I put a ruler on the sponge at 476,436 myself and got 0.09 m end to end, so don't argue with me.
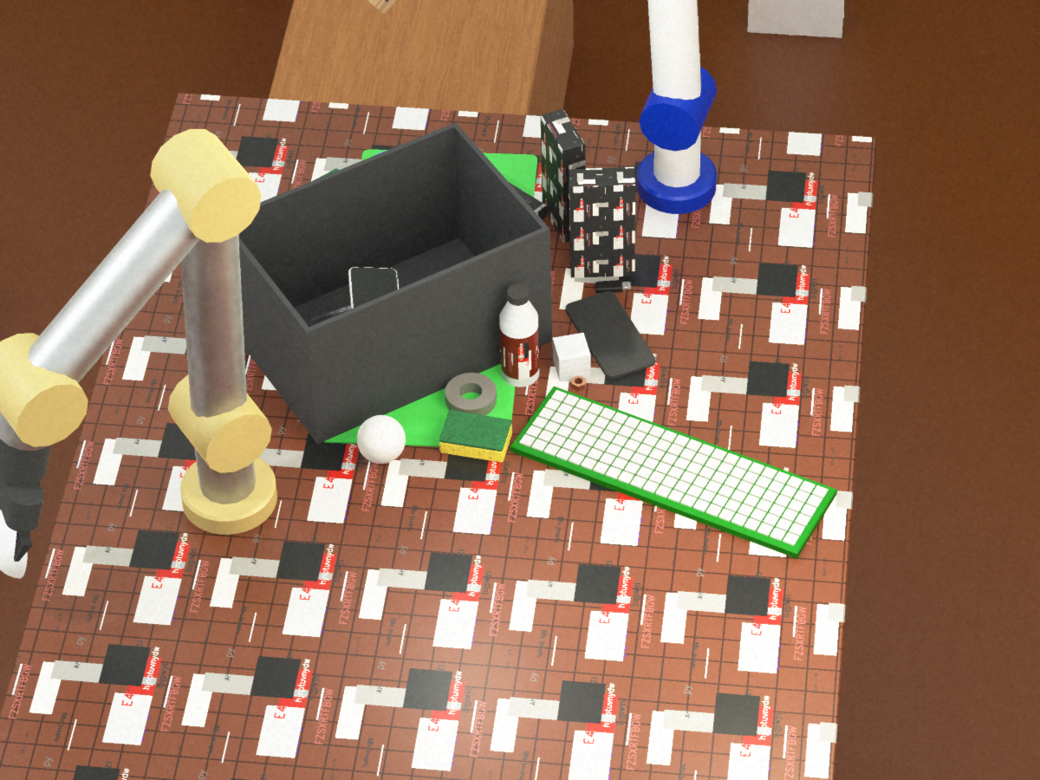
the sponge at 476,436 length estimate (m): 0.09
